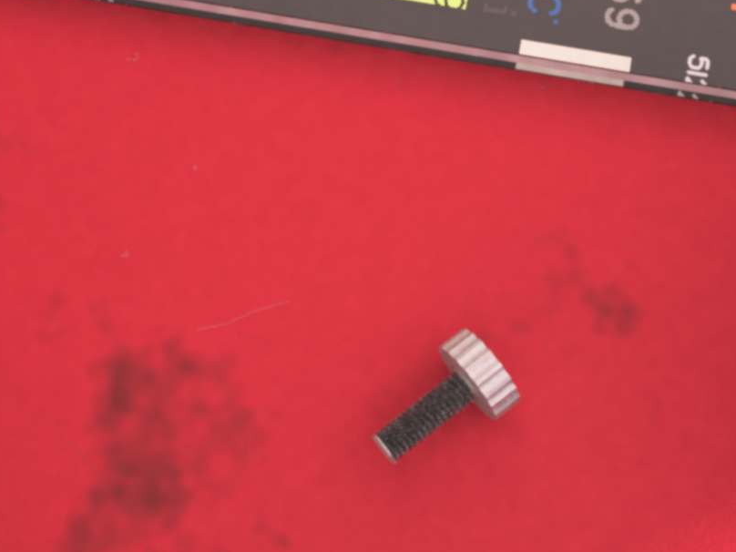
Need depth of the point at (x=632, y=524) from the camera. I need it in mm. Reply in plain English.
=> Close to 335 millimeters.
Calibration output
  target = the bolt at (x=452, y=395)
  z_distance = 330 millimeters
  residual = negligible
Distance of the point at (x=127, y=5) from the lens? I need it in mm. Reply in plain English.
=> 363 millimeters.
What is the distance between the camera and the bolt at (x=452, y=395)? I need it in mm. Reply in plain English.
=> No need to estimate: it's 330 millimeters.
